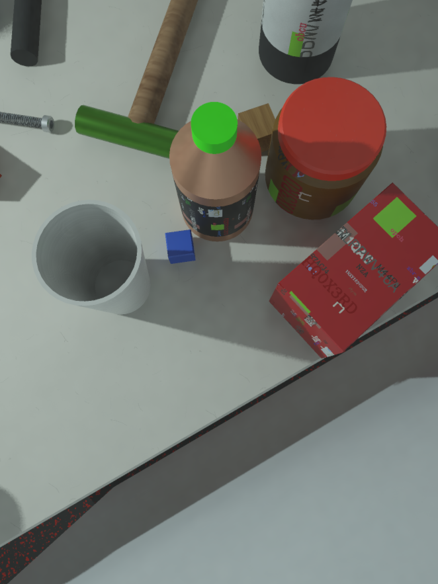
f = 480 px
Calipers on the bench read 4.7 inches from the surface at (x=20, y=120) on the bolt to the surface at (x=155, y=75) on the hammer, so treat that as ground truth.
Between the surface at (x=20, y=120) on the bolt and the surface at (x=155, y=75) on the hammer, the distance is 4.7 inches.
